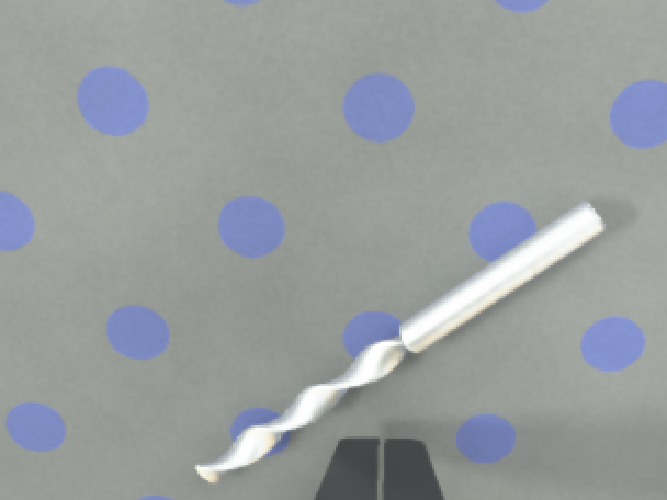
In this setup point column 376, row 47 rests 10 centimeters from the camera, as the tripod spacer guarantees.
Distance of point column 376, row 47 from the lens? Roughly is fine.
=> 10 centimeters
